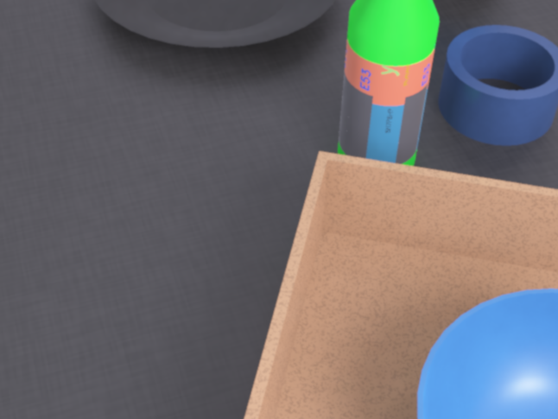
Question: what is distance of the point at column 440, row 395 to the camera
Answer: 0.515 m

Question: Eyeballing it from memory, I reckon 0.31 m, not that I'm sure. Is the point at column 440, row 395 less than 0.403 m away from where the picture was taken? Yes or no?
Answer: no

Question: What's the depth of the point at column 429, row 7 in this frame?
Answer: 0.601 m

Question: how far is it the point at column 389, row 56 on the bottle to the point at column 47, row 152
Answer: 0.283 m

